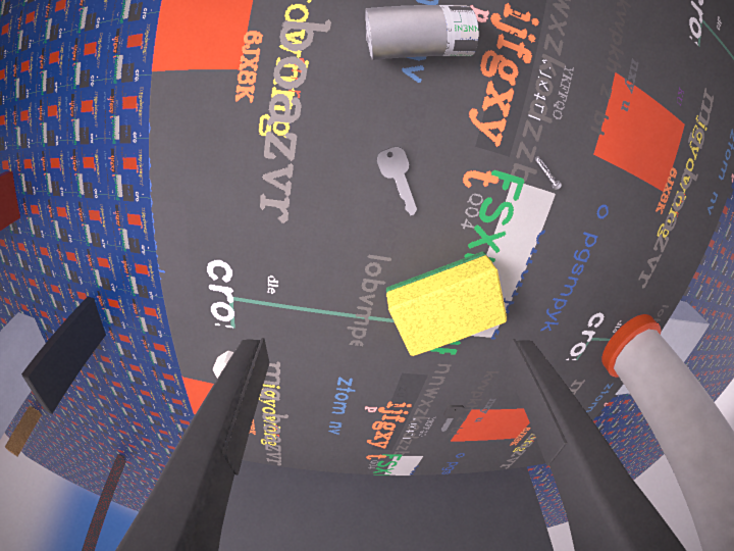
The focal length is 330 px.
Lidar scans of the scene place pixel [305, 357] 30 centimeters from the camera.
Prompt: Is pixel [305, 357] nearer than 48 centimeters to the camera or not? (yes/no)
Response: Yes.

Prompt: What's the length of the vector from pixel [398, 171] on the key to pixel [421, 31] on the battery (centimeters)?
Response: Approximately 9.4 centimeters.

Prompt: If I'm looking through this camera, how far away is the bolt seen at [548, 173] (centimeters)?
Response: Approximately 21 centimeters.

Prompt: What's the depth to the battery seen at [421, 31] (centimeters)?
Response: Approximately 14.1 centimeters.

